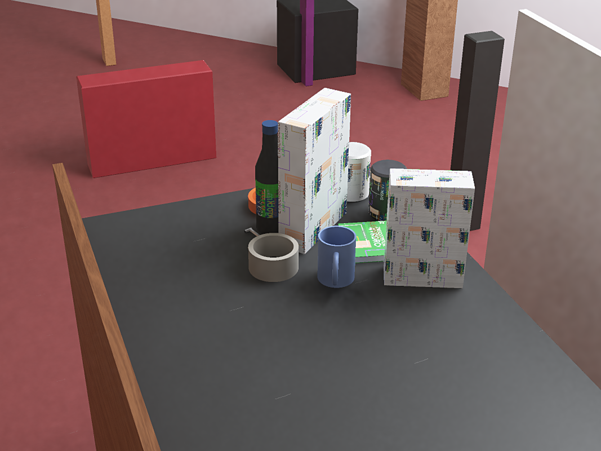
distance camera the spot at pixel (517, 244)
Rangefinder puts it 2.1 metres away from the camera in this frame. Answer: It's 2.1 metres away.
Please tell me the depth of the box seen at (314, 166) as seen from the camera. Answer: 1.62 metres.
